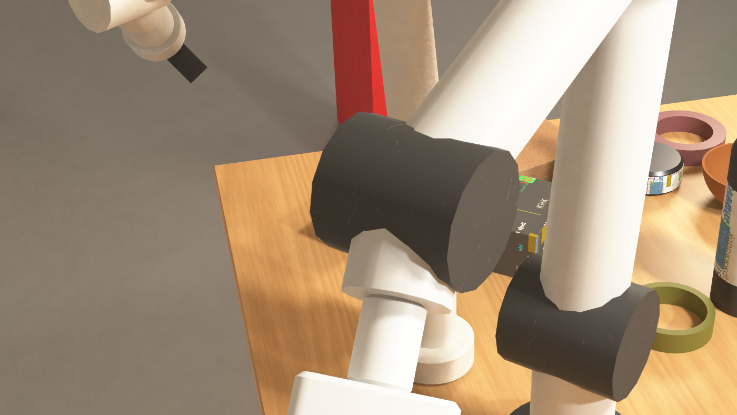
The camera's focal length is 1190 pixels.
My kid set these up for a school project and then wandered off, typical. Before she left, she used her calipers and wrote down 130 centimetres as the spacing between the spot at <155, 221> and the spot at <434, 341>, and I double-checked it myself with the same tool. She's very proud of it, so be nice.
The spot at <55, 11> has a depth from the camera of 303.6 centimetres.
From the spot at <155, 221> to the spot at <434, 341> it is 130 centimetres.
